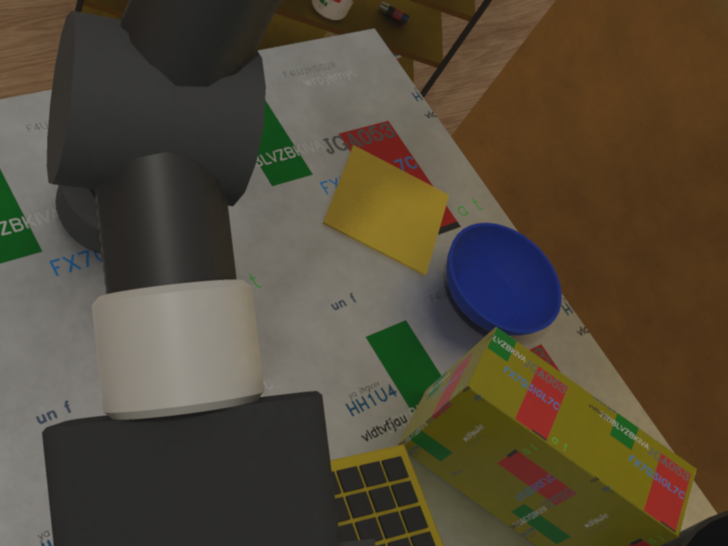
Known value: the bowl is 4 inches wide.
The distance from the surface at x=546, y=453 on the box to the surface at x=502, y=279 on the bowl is 9 inches.
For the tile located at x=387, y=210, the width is 4 inches.
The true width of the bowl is 4 inches.
